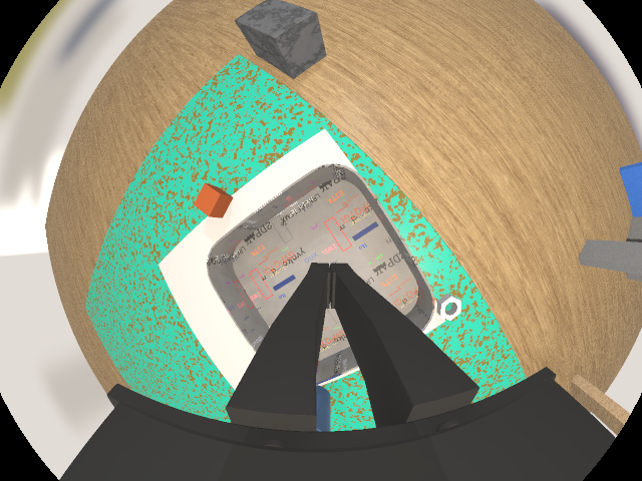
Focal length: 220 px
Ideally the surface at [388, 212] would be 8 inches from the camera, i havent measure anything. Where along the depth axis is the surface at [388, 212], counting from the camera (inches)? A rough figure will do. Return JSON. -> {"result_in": 11}
